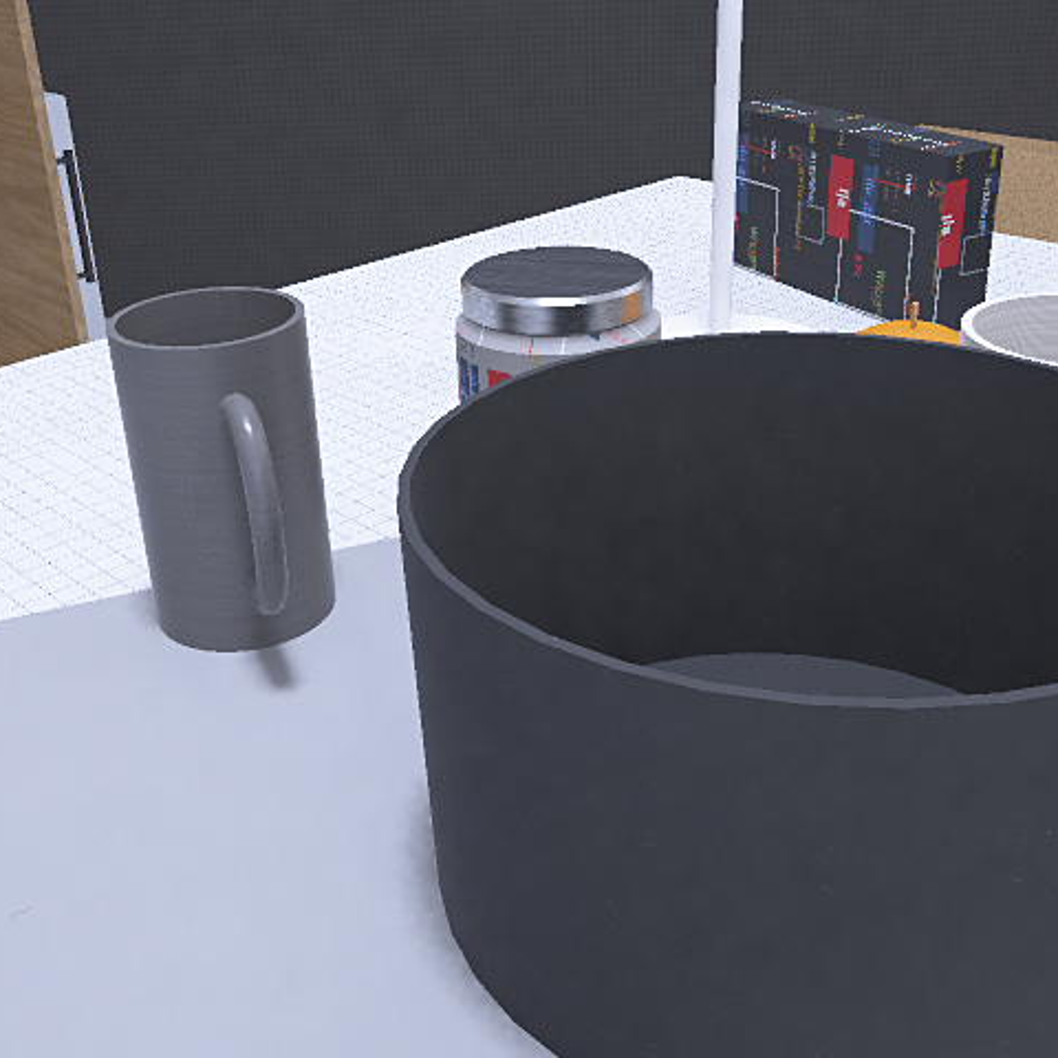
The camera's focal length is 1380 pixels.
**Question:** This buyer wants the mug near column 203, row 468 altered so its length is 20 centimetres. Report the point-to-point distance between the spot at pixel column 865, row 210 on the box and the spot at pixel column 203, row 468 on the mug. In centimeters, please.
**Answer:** 45.6

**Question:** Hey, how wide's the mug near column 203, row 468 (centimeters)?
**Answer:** 6.2

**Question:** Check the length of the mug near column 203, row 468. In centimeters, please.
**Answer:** 12.9

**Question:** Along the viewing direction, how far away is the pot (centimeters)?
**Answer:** 44.3

